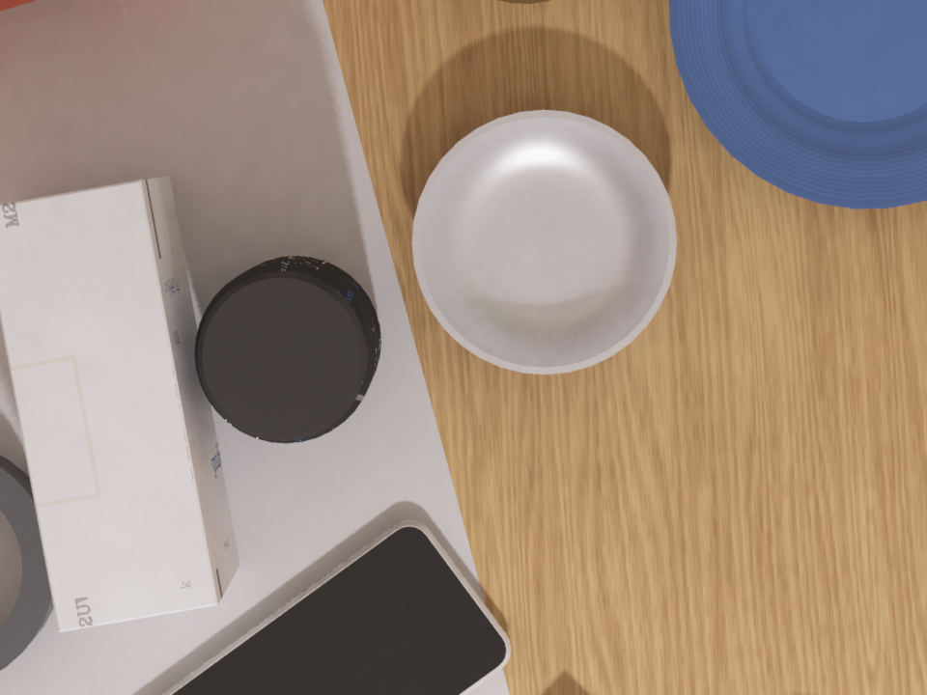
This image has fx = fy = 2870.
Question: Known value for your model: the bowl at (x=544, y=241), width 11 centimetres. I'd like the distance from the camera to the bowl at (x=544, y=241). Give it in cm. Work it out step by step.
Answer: Real size = 11.0 cm (as stated)
Endpoints: (451, 335), (637, 149)
Apparent size = sqrt((637 - 451)^2 + (335 - 149)^2) = 263 px
Depth = focal length * real size / apparent size = 2870 * 11.0 / 263 = 120.0 cm
